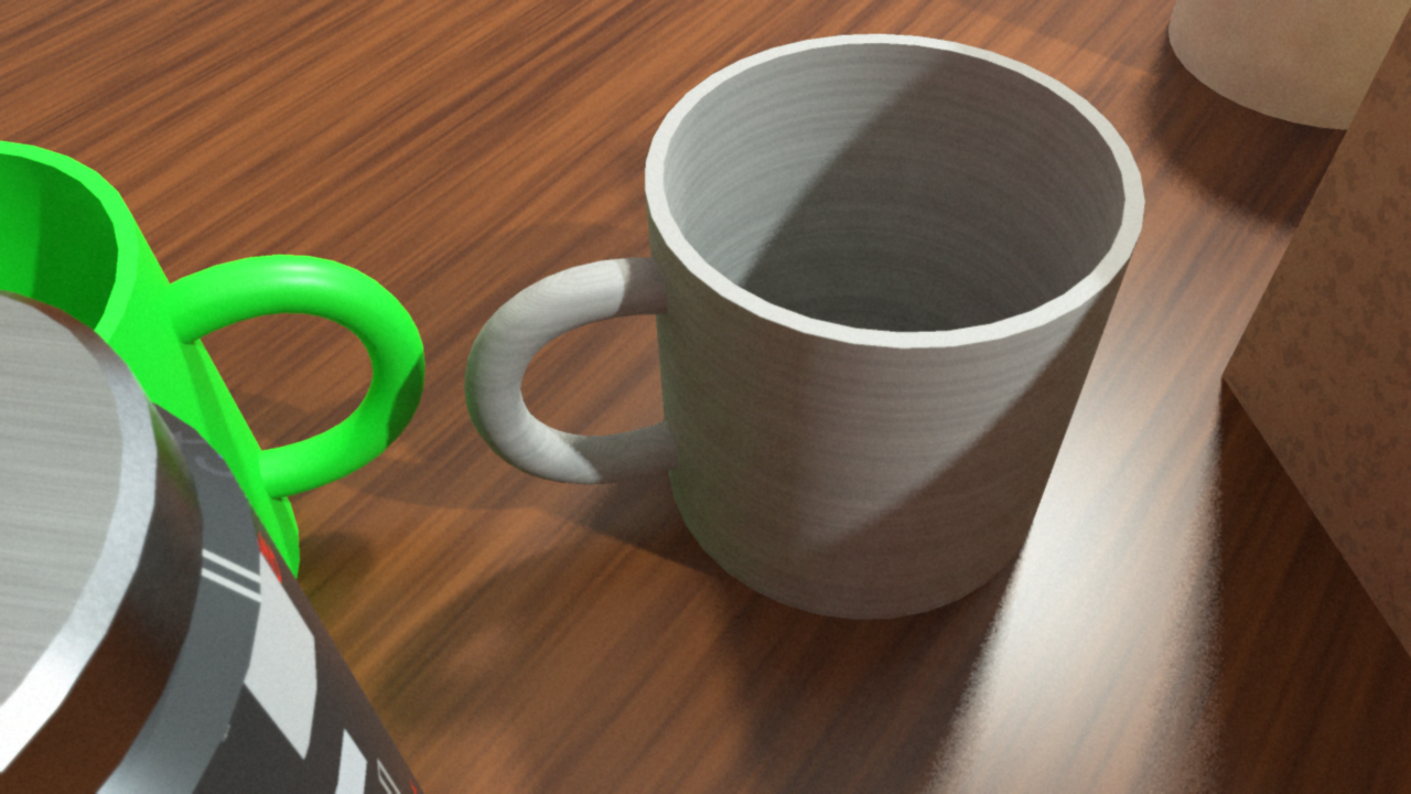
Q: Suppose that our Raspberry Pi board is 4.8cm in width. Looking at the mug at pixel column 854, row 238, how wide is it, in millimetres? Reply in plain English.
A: Just about 82mm.
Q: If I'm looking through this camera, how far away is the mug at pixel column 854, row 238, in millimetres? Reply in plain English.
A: It's 244mm away.
